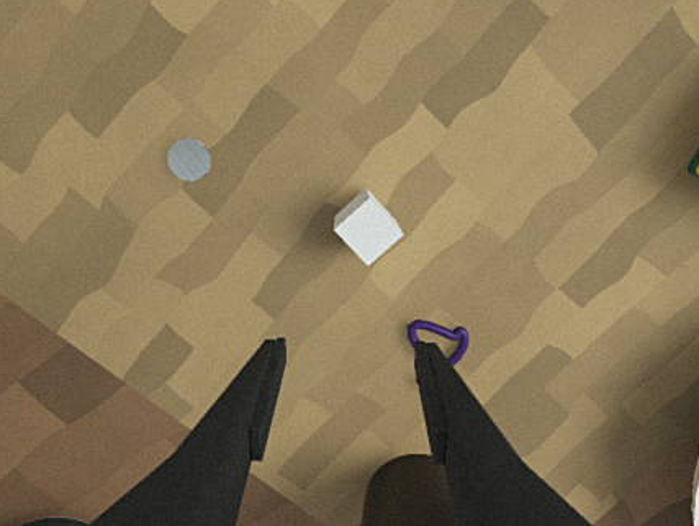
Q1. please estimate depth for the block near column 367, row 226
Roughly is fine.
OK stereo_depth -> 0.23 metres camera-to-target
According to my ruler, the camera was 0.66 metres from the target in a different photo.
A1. 0.23 metres.

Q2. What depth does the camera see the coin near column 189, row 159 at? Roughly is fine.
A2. 0.25 metres.

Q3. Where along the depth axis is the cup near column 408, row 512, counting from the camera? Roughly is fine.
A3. 0.25 metres.

